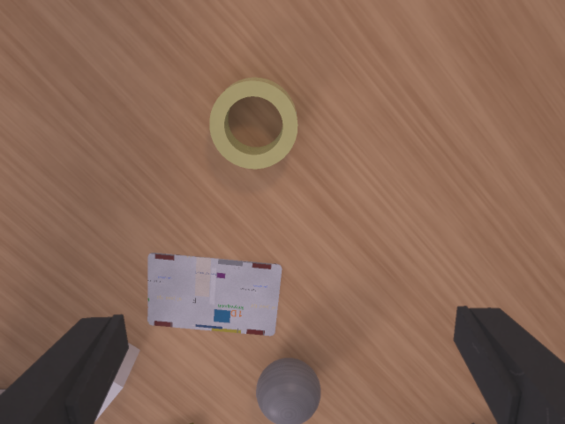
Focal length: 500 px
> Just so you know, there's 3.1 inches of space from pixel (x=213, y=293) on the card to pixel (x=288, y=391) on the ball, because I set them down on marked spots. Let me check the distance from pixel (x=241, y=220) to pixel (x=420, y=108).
5 inches.
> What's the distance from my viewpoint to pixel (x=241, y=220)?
12.4 inches.
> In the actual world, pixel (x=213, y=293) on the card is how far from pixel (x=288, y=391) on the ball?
3.1 inches.
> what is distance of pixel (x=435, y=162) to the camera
11.9 inches.
